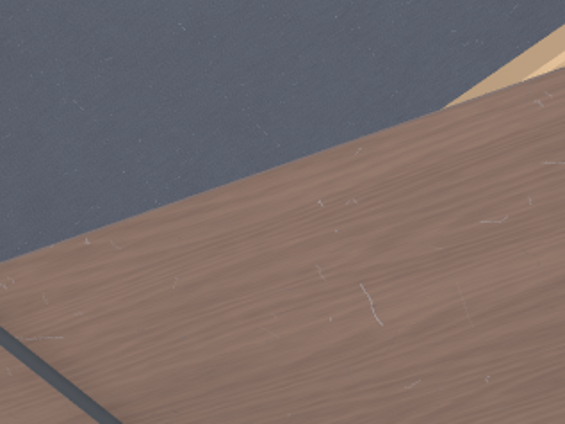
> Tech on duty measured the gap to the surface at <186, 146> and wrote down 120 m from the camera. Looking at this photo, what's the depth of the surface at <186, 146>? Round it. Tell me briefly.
About 119 cm, going by the photo. Is 120 m a typo?
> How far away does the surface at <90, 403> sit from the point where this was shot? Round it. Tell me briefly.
I'd say 37 cm.
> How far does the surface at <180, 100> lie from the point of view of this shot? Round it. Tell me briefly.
117 cm from the camera.
